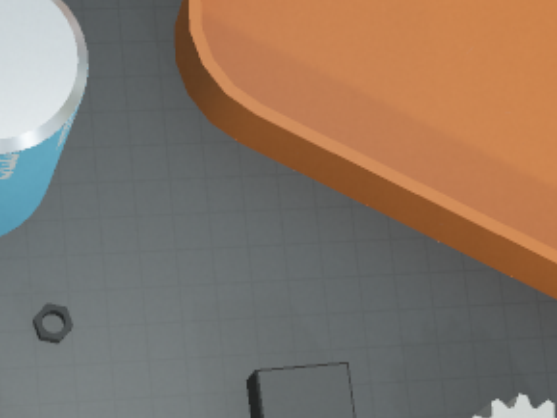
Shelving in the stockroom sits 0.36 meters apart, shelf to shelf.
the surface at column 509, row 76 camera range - 1.05 meters
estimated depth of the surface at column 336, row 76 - 1.03 meters
